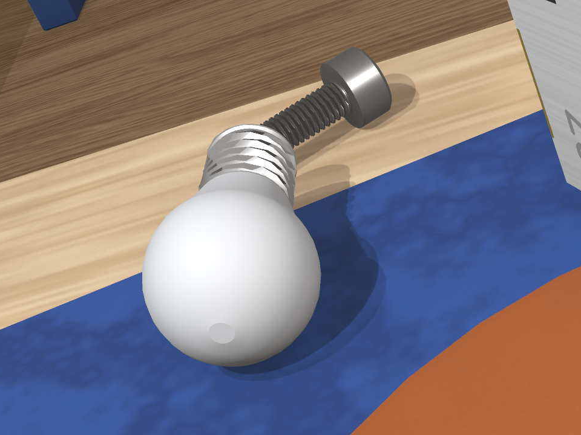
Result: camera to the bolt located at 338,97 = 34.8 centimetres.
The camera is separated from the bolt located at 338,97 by 34.8 centimetres.
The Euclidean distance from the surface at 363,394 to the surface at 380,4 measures 148.9 centimetres.
